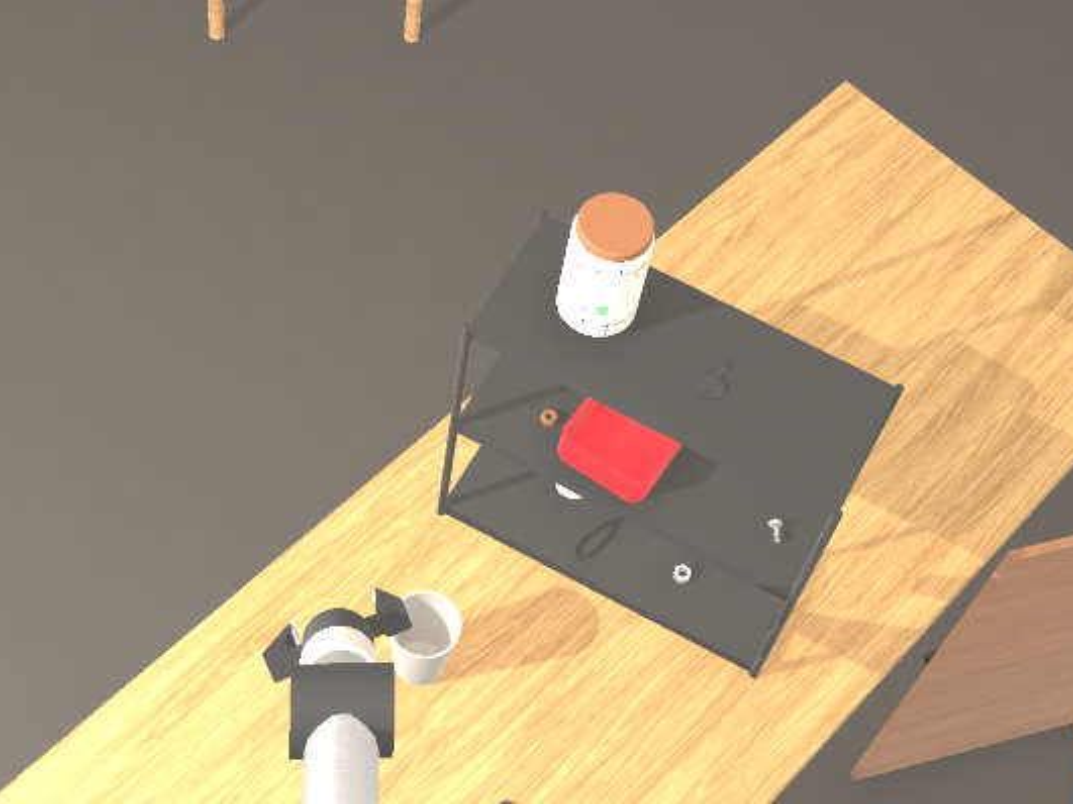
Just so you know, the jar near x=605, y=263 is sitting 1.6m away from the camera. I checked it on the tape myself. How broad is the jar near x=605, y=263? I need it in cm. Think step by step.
Distance from the camera ≈ 160.0 cm (given)
Endpoints: (567, 256), (646, 273)
Span in the image = sqrt((646 - 567)^2 + (273 - 256)^2) = 81 px
Focal length ≈ 1880 px
Actual span = distance from the camera * span in the image / focal length = 160.0 * 81 / 1880 = 6.9 cm
